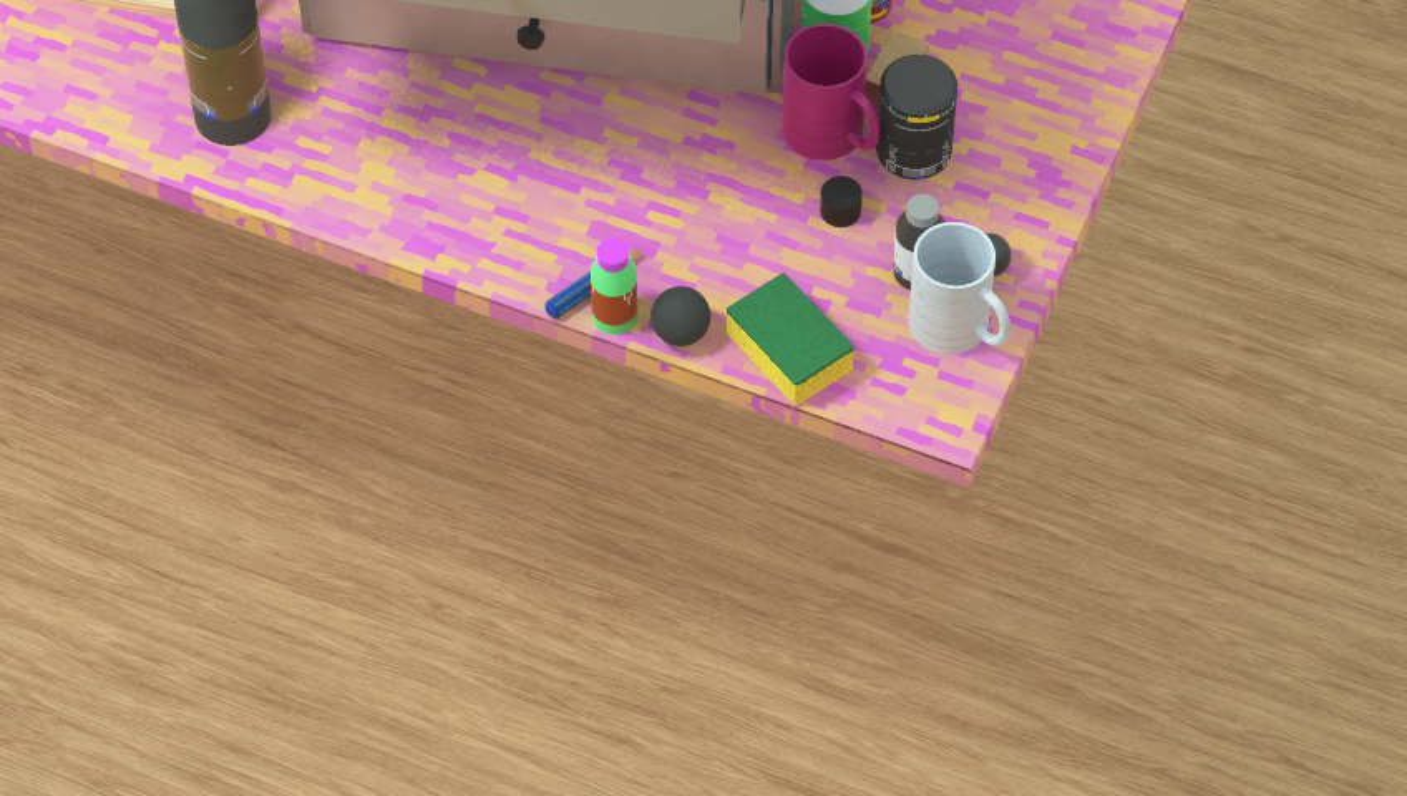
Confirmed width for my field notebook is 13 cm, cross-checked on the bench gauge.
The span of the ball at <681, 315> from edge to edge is 5 cm.
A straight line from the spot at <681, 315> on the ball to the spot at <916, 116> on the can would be 30 cm long.
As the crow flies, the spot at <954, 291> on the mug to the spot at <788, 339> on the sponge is 16 cm.
